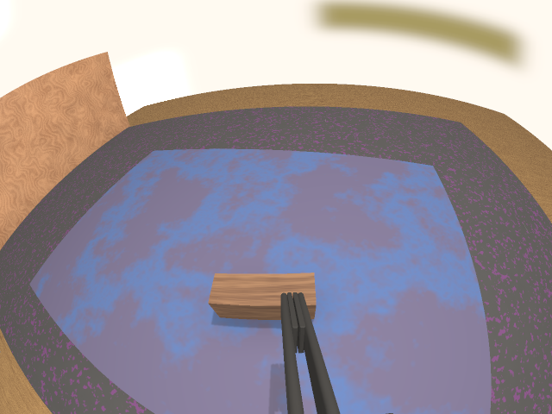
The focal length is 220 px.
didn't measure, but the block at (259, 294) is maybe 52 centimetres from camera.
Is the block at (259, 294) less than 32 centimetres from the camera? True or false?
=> true
